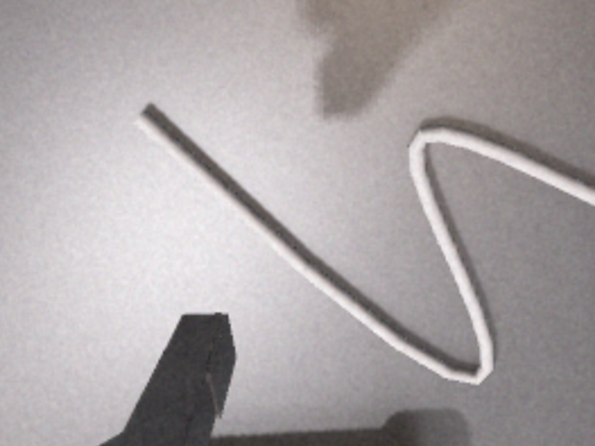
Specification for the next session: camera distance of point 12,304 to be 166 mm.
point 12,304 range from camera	183 mm
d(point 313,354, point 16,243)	79 mm
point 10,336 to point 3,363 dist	11 mm
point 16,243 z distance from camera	174 mm
